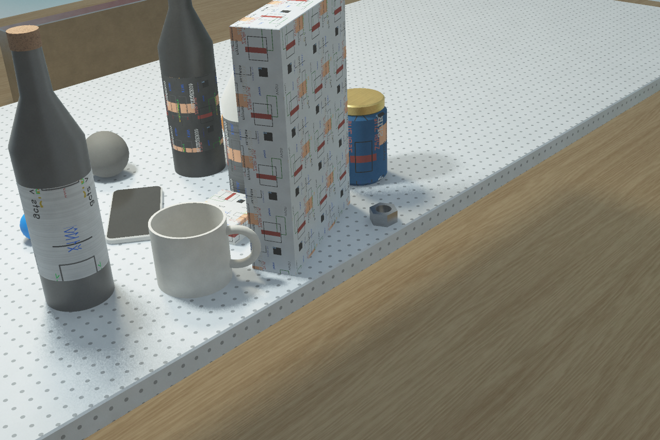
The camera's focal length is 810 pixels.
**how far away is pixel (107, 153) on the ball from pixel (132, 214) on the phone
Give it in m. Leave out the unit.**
0.13

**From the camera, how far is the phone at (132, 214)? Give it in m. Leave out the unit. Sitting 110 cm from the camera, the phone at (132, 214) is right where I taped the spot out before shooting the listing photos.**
1.1

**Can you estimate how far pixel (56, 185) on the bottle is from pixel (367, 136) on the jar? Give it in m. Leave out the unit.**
0.451

